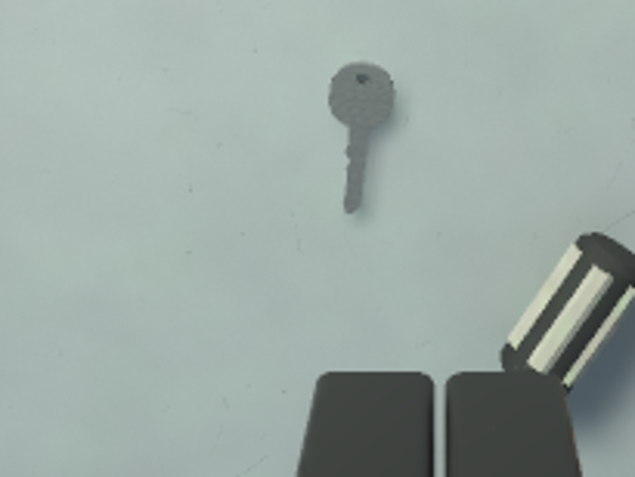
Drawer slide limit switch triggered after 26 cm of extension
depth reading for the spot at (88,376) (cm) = 40
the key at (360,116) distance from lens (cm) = 35
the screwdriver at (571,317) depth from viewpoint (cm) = 35
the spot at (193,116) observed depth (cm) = 36
